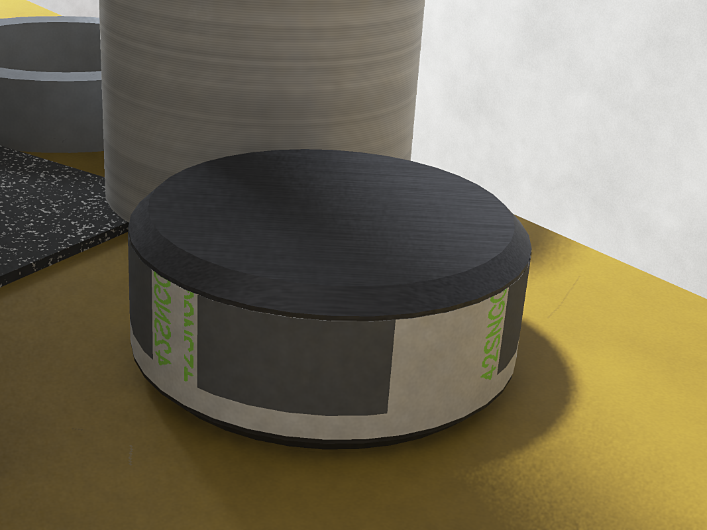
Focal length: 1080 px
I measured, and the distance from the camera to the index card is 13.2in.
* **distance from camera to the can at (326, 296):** 7.6in.
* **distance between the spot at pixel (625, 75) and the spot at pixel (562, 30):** 2.1in.
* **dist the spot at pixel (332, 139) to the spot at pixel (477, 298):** 3.5in.
